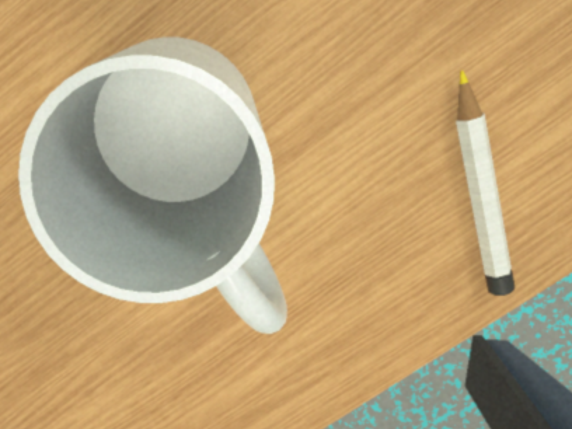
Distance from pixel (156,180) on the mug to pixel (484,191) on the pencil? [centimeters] 12.7
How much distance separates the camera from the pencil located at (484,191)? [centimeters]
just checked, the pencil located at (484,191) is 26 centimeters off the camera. 26
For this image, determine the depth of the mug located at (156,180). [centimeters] 25.3
